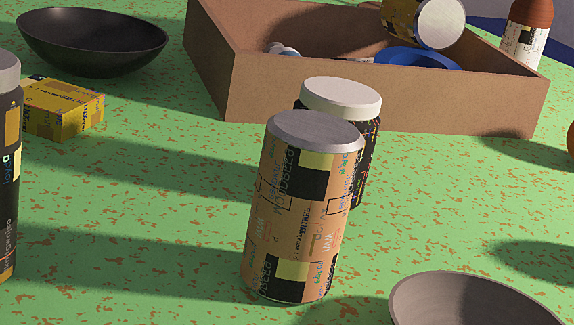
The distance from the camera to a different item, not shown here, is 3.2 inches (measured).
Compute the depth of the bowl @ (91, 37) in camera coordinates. approx. 37.8 inches
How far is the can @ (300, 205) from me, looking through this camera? approx. 20.3 inches
